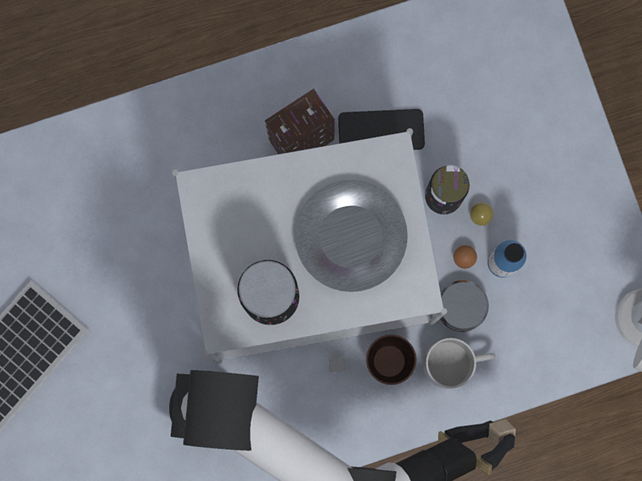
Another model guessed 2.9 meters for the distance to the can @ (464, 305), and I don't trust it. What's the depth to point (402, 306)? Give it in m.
About 2.16 meters.
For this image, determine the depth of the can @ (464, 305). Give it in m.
About 2.4 meters.
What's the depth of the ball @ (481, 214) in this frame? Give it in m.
About 2.42 meters.
